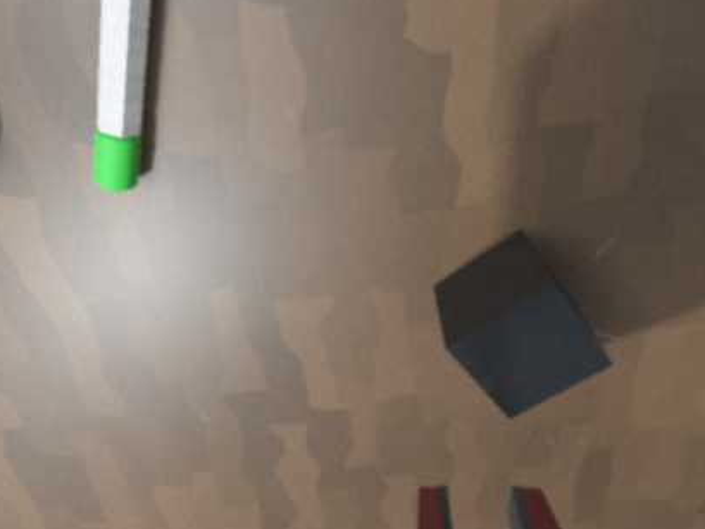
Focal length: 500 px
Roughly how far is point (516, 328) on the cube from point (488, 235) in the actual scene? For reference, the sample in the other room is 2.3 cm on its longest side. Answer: 2.8 cm
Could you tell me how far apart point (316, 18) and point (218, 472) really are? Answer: 14.1 cm
